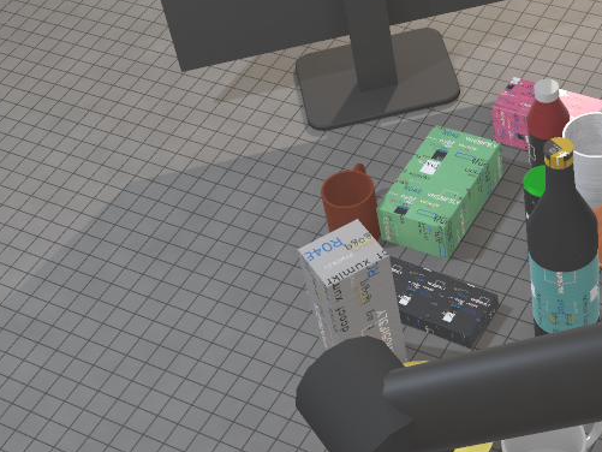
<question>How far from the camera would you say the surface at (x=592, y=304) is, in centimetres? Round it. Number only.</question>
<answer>158</answer>
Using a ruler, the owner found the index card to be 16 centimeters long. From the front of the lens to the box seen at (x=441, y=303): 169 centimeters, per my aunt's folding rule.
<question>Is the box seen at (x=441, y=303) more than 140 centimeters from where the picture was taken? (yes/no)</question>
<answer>yes</answer>
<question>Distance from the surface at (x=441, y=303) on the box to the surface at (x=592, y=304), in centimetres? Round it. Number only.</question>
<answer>19</answer>
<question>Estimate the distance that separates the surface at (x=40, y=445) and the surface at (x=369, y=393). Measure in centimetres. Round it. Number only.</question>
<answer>67</answer>
